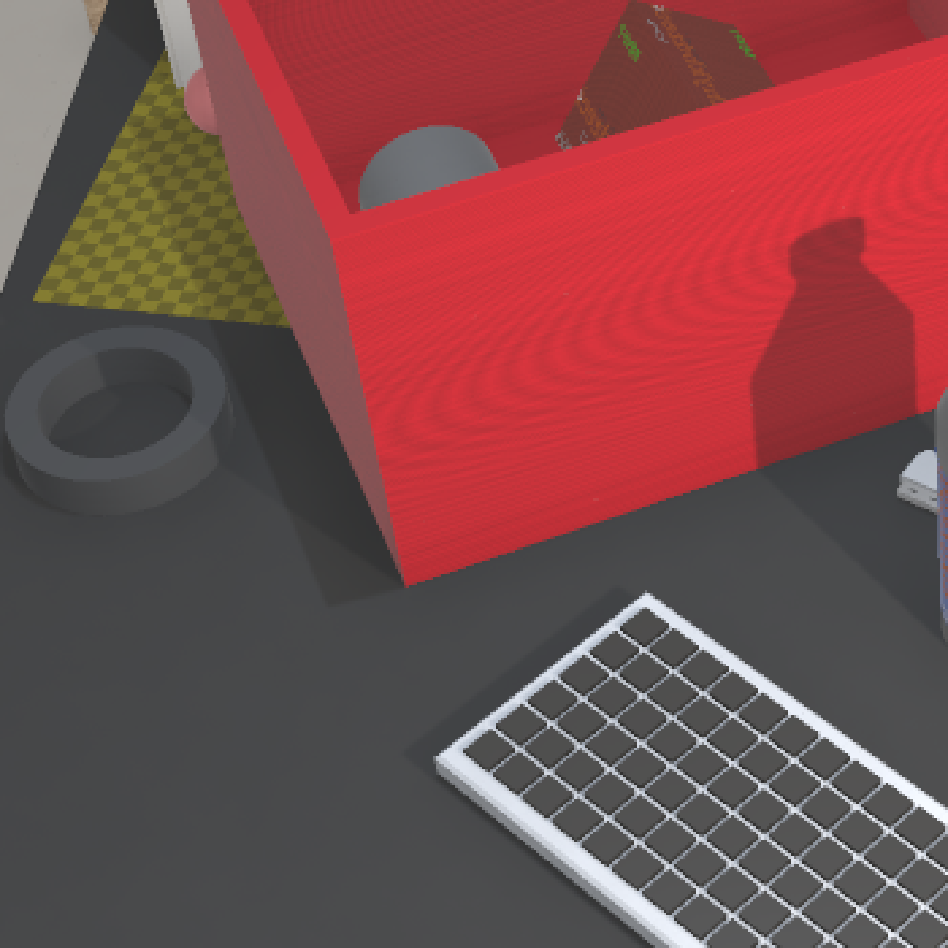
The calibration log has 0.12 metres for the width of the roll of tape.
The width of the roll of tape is 0.12 metres.
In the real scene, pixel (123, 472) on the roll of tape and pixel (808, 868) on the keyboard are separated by 0.46 metres, point to point.
